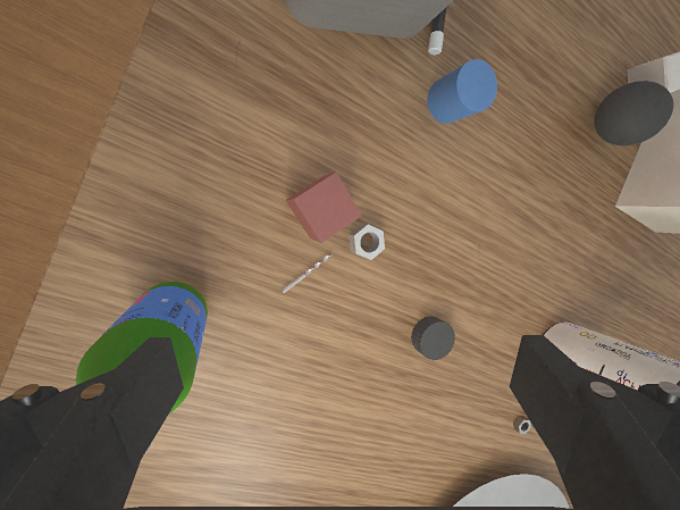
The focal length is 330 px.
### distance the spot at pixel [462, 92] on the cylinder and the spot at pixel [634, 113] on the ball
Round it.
~18 centimetres

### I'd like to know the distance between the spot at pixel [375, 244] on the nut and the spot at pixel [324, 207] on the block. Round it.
That's roughly 7 centimetres.

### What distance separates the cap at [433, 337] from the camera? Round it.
Its depth is about 30 centimetres.

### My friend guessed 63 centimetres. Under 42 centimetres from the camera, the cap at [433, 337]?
Yes

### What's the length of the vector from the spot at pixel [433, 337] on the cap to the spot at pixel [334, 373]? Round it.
About 9 centimetres.

